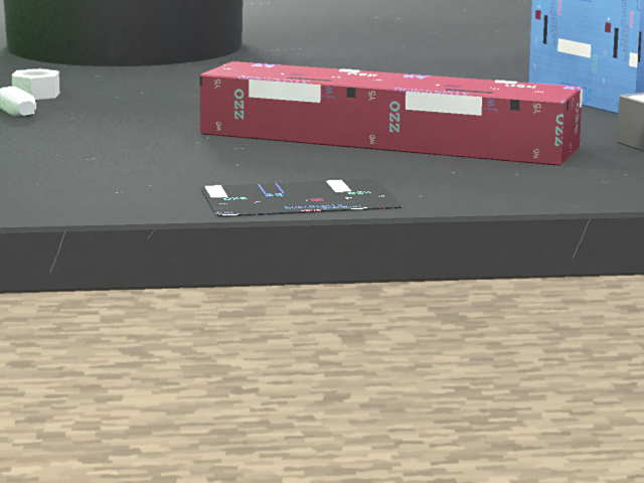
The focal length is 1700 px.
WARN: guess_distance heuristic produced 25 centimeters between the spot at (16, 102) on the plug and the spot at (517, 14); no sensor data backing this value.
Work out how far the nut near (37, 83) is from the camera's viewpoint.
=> Estimated at 100.7 centimeters.
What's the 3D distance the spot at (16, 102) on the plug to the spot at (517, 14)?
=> Just about 53.5 centimeters.
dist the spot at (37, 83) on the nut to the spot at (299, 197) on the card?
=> Close to 28.2 centimeters.
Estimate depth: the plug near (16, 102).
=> I'd estimate 95.3 centimeters.
